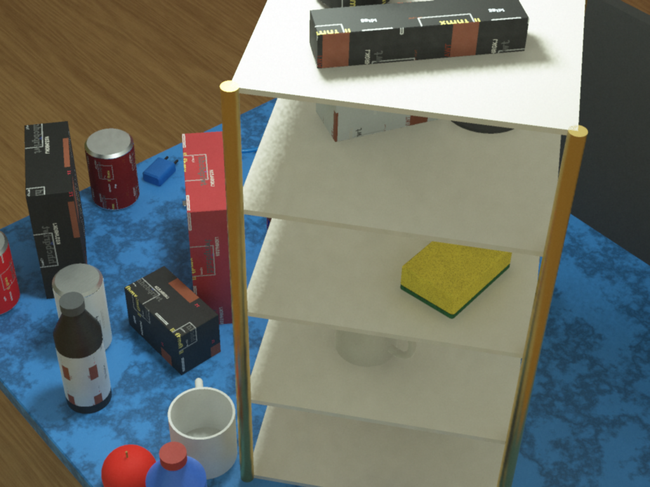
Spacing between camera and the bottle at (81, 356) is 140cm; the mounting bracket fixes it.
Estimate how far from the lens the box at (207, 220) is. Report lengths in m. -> 1.46 metres
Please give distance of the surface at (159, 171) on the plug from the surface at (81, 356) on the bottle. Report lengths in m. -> 0.475 metres
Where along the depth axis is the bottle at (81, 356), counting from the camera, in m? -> 1.4 metres
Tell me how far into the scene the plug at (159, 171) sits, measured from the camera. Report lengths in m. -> 1.803 metres
